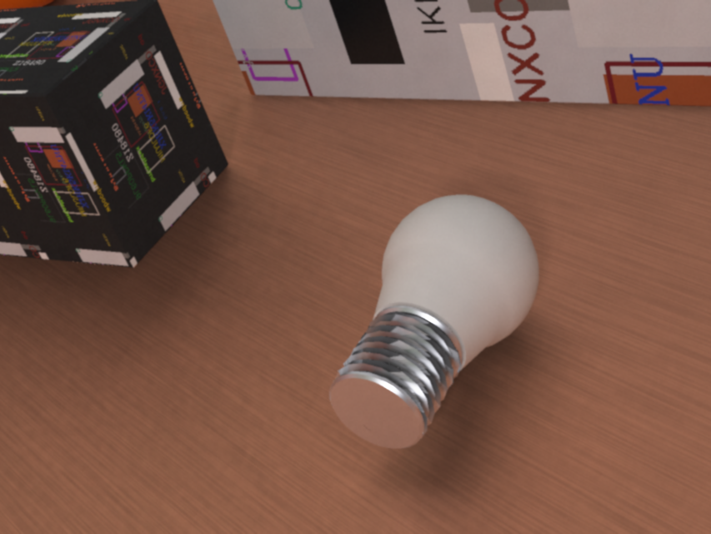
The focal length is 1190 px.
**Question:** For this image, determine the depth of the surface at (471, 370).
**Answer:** 320 millimeters.

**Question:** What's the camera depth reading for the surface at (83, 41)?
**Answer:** 402 millimeters.

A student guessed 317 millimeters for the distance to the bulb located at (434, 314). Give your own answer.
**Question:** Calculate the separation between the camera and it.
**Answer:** 293 millimeters.

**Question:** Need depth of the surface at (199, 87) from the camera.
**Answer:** 520 millimeters.

